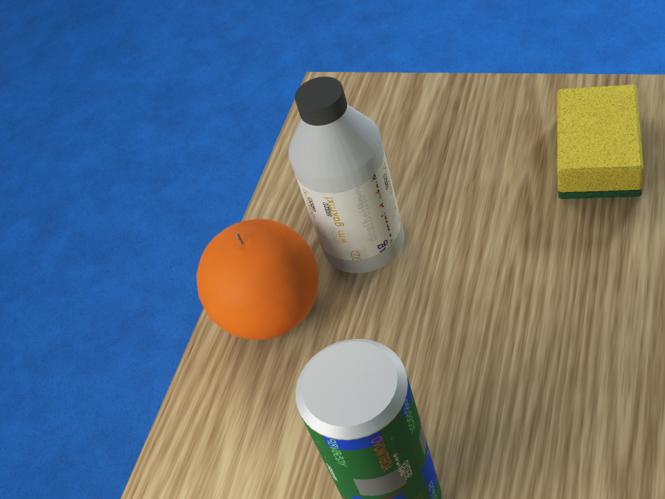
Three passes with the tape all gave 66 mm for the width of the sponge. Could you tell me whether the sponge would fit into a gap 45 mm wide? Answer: no
